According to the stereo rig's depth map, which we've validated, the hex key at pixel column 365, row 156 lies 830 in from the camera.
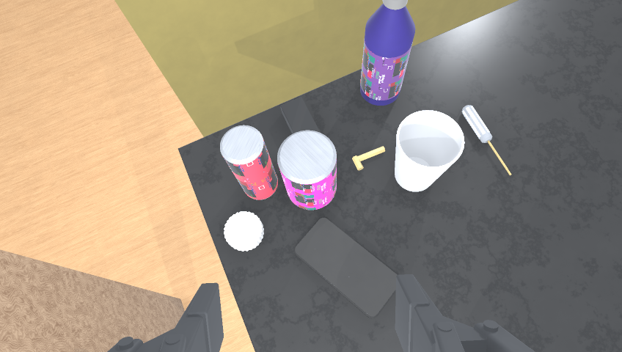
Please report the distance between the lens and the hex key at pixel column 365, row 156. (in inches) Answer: I think there's been a mix-up: it looks like 23.2 in, not 830 in.
